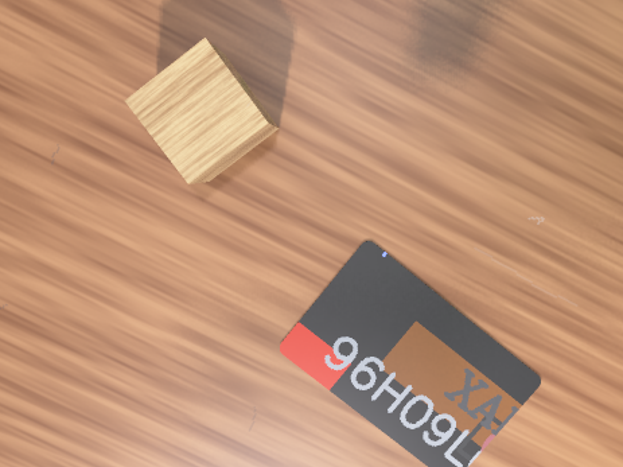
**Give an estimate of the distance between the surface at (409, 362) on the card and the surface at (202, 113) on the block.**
116mm

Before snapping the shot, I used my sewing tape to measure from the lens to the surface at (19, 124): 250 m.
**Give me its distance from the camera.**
250 m can't be right. It looks like about 253mm.

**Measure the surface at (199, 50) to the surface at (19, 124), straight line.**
81mm

